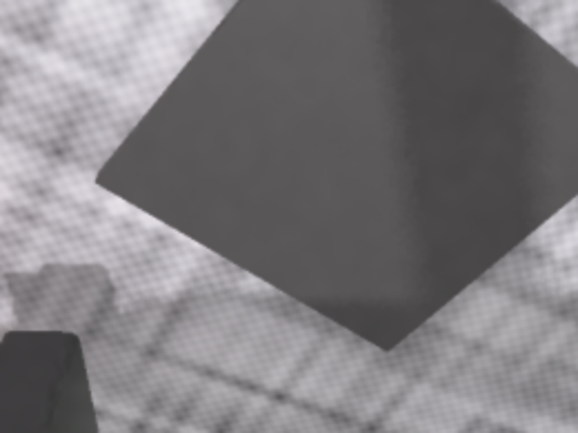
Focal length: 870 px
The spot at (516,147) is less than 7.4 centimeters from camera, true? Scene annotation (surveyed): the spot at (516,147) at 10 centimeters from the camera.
No
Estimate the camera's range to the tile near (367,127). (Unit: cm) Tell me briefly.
Along the camera's viewing axis, the tile near (367,127) is 9.9 centimeters out.
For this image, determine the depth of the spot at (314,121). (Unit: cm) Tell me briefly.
The camera sees the spot at (314,121) at a depth of 9.9 centimeters.
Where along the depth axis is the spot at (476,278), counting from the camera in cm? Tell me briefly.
The distance between the lens and the spot at (476,278) is 11.3 centimeters.
